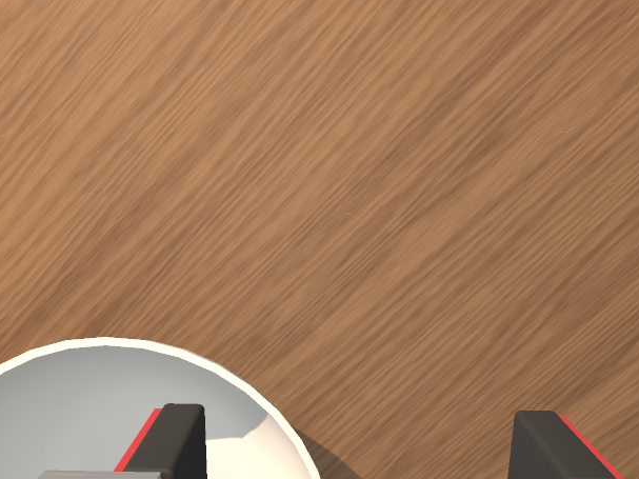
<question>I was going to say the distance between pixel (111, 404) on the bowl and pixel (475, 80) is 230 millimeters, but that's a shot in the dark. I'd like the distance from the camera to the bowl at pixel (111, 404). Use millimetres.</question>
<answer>187</answer>
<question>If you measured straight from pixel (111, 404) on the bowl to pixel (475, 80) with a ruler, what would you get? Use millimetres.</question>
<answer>200</answer>
